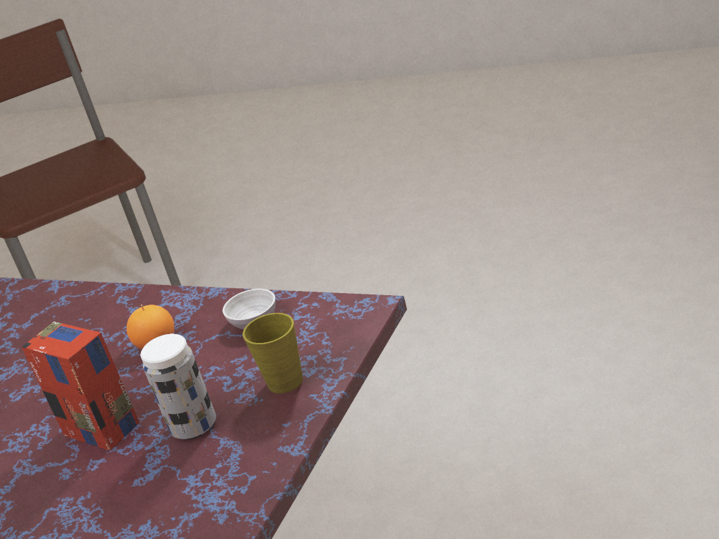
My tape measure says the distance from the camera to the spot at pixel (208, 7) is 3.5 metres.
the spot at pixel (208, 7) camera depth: 3.5 metres.
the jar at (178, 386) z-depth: 1.09 metres.
